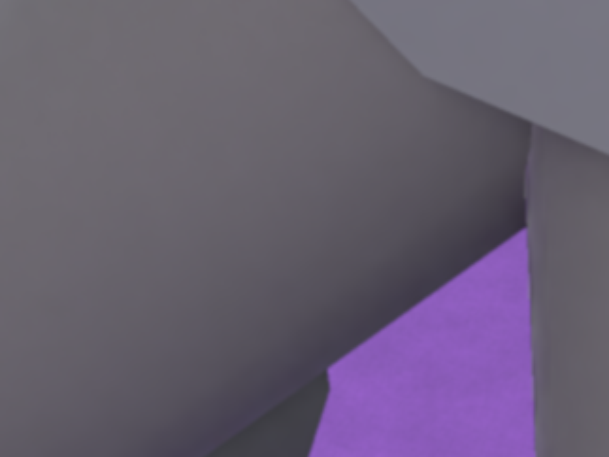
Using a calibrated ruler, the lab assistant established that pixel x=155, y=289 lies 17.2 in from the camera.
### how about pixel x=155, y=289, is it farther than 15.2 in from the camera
Yes

